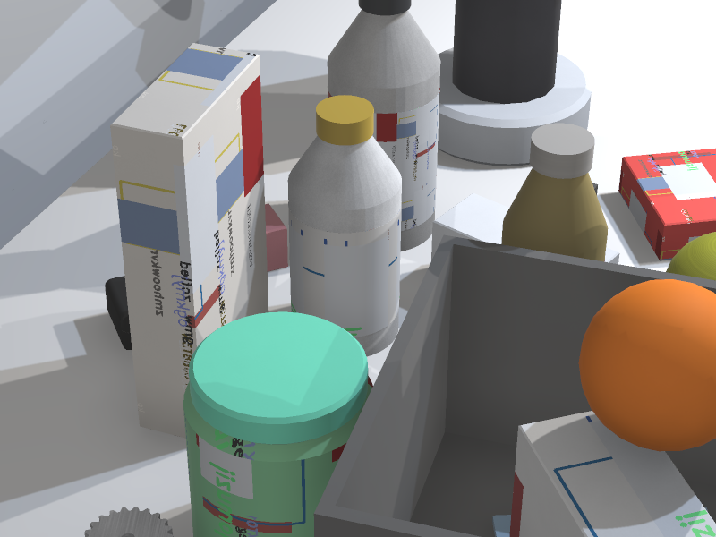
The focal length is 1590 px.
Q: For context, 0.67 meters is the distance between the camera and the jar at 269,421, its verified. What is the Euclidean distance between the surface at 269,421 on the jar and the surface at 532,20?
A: 0.433 meters
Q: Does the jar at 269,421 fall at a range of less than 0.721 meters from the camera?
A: yes
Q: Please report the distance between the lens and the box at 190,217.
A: 0.741 meters
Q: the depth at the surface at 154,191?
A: 0.737 meters
